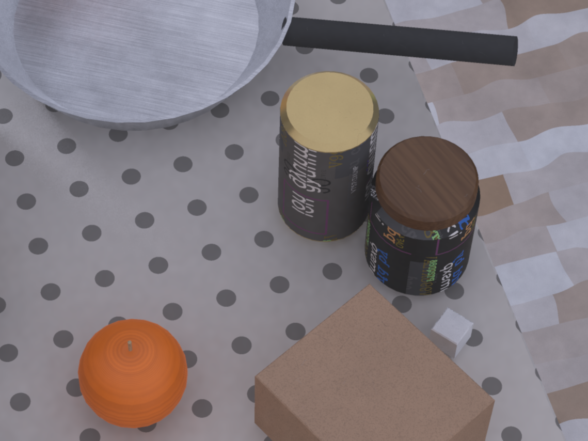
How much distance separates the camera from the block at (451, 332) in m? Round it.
about 1.3 meters

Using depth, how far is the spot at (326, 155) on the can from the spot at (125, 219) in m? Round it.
about 0.2 meters

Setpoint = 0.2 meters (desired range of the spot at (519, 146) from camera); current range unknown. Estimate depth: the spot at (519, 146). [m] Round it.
about 2.3 meters

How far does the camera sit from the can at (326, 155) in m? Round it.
about 1.3 meters

